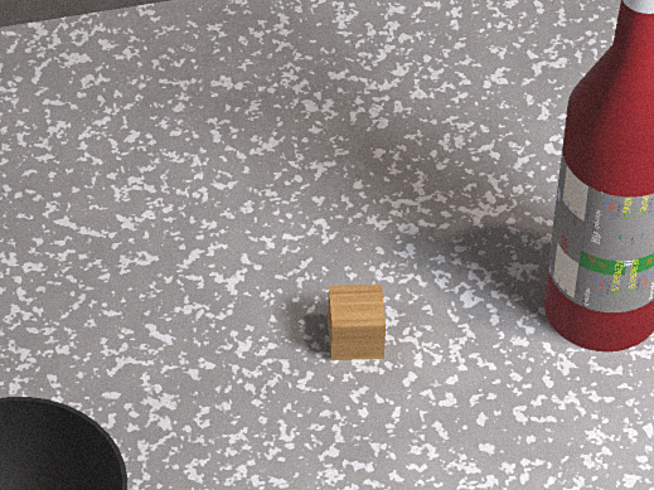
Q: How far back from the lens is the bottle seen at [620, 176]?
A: Approximately 1.8 meters.
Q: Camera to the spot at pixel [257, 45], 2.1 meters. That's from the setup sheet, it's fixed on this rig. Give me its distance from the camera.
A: 2.1 meters.
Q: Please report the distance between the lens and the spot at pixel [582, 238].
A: Approximately 1.85 meters.
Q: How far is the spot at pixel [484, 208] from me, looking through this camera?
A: Approximately 2 meters.
